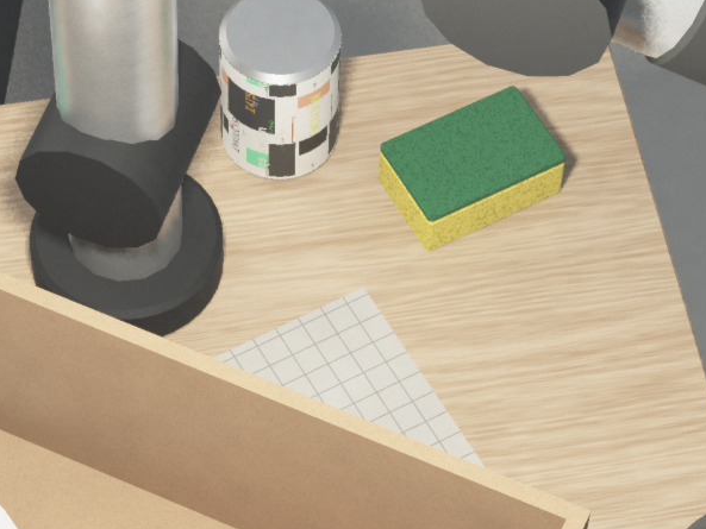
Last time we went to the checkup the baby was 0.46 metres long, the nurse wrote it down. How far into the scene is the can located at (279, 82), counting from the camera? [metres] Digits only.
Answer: 1.75
